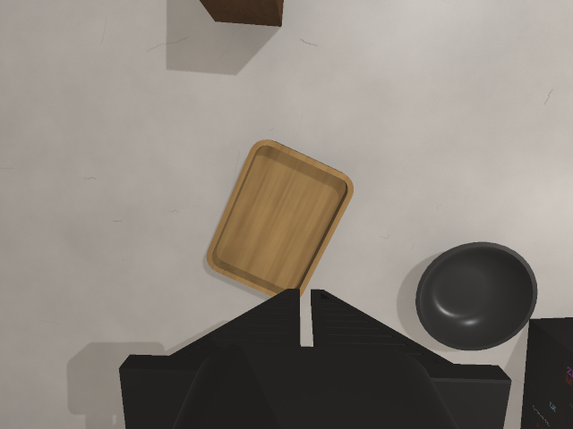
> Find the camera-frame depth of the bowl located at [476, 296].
It's roughly 25 cm from the lens.
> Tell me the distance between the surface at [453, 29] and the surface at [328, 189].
roughly 13 cm
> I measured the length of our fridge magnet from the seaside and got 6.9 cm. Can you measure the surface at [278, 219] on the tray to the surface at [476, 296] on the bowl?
Roughly 16 cm in a straight line.
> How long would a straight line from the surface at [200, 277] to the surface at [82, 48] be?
It's about 18 cm.
